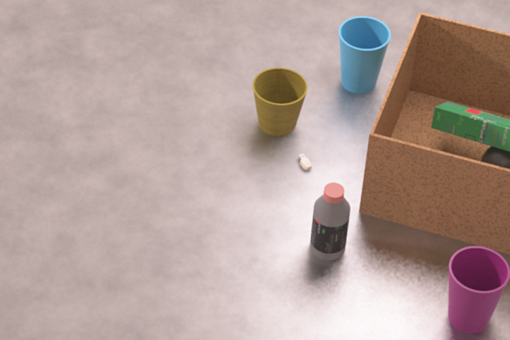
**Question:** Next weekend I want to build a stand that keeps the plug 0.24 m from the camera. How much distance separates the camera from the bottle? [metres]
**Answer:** 2.15

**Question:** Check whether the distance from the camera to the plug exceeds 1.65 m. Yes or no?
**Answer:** Yes

